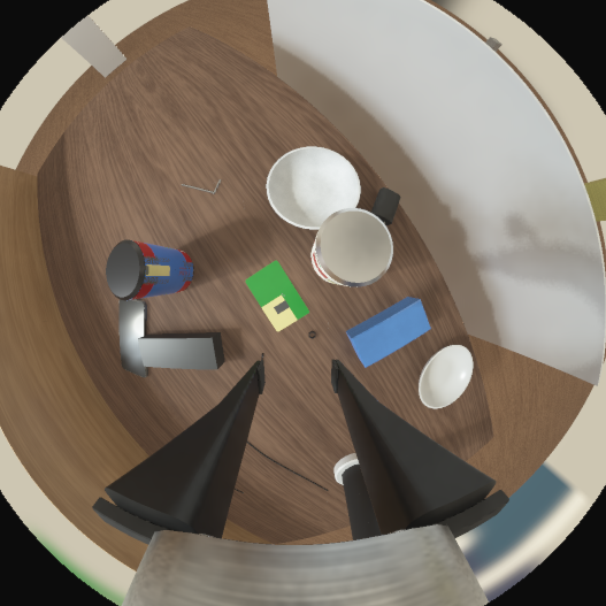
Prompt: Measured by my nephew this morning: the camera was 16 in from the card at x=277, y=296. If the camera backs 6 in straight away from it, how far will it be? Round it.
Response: 22 in.

